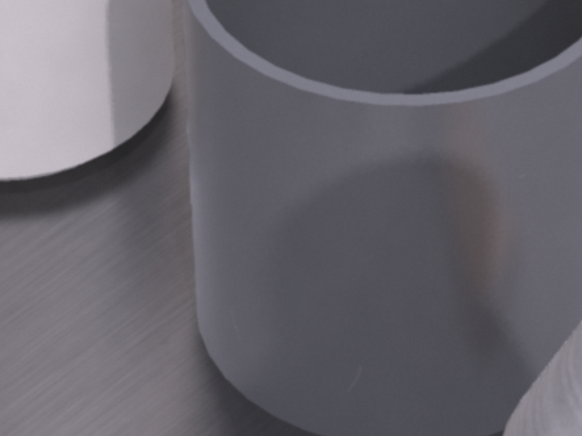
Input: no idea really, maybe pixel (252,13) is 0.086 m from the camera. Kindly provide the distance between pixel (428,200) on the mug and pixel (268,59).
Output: 0.079 m
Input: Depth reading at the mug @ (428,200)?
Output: 0.59 m
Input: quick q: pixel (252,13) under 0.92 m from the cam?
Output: yes
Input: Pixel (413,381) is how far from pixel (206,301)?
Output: 0.047 m
